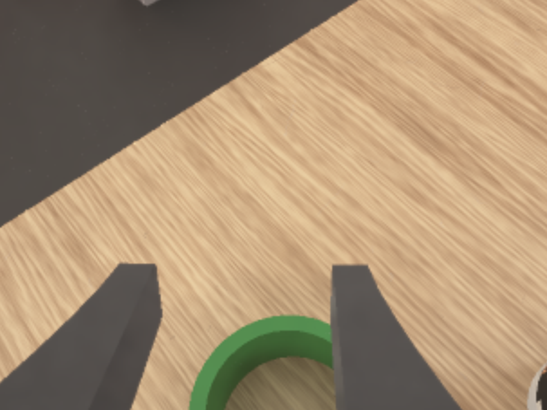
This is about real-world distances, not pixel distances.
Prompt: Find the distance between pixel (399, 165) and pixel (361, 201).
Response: ~4 centimeters

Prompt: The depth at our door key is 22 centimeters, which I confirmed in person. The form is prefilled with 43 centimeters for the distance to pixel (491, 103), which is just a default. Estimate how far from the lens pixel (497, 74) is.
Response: ~42 centimeters

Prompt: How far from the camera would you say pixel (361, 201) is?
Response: ~37 centimeters

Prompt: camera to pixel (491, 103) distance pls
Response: ~40 centimeters

